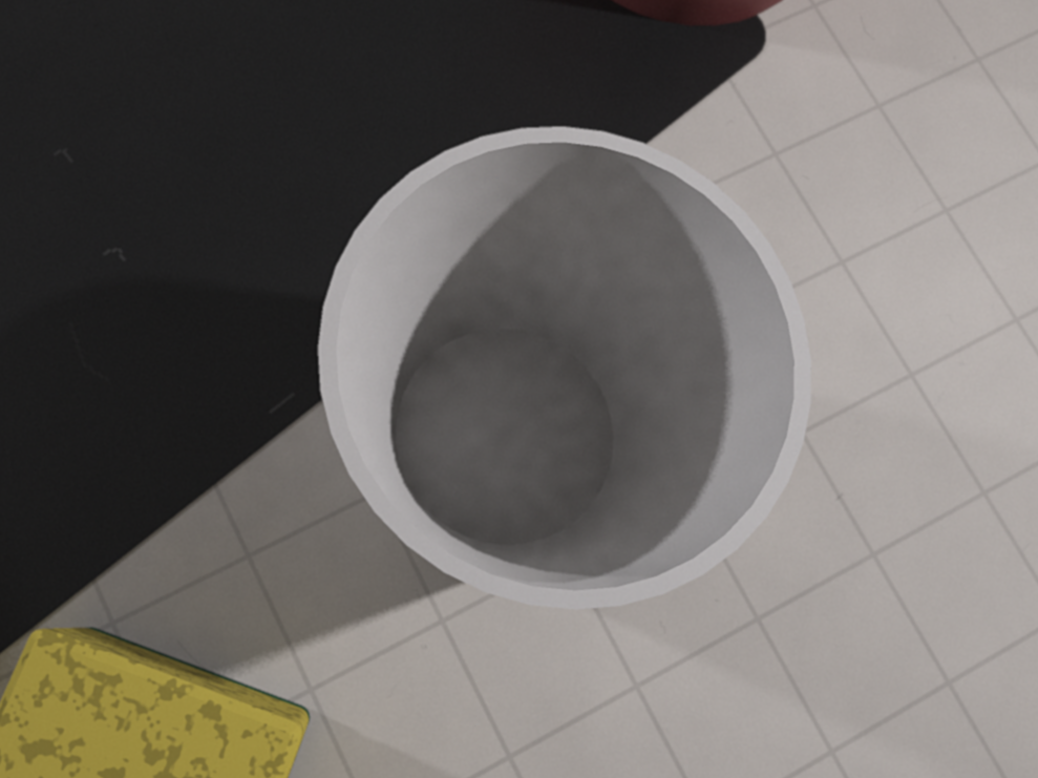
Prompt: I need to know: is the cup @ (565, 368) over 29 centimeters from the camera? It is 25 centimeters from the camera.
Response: no

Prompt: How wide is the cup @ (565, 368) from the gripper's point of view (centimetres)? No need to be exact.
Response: roughly 9 centimeters

